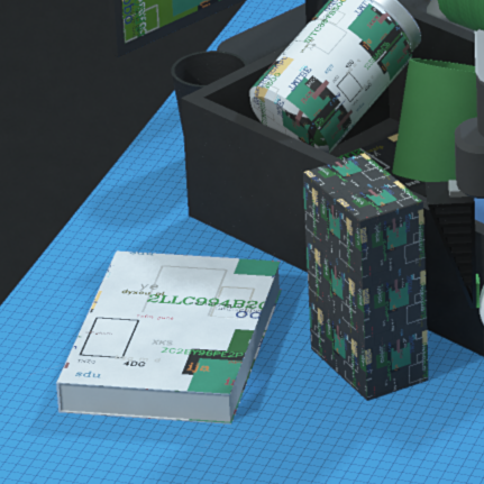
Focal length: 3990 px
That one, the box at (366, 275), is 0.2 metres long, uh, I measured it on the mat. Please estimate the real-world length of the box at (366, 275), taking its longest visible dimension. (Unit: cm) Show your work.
Physical span: about 20.0 cm (from the question)
There's nothing to calculate: the length is 20.0 cm.
